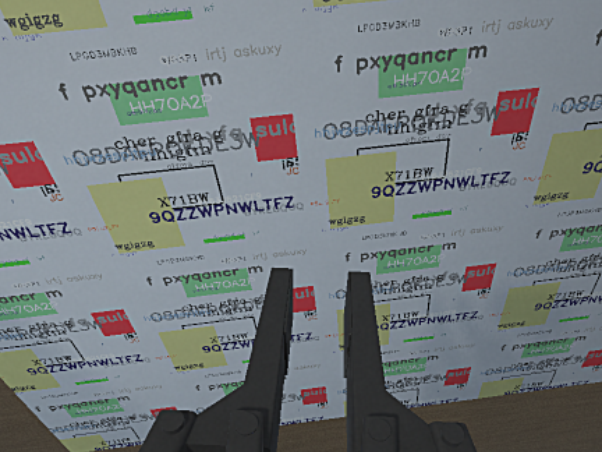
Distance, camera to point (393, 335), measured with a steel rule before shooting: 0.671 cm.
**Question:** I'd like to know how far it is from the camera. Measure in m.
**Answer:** 0.671 cm can't be right. It looks like about 0.671 m.

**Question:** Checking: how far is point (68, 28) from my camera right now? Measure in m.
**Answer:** 0.38 m

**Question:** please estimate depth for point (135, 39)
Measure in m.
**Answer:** 0.387 m

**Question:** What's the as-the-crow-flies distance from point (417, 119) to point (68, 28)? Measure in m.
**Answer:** 0.31 m

